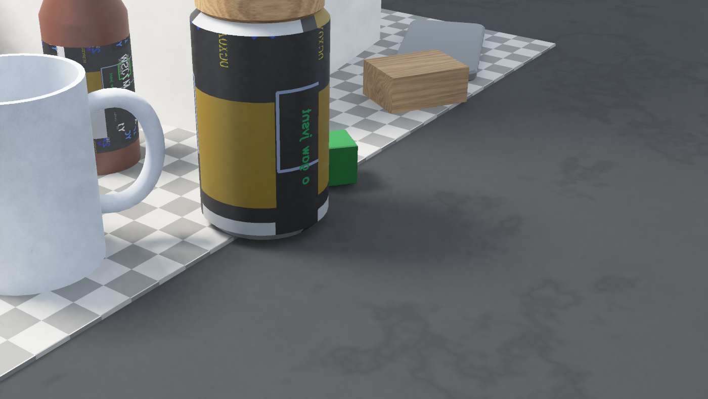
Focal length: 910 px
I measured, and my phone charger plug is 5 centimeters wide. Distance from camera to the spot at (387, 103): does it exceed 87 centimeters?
No.
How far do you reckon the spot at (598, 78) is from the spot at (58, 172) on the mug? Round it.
48 centimeters.
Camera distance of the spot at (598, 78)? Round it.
75 centimeters.
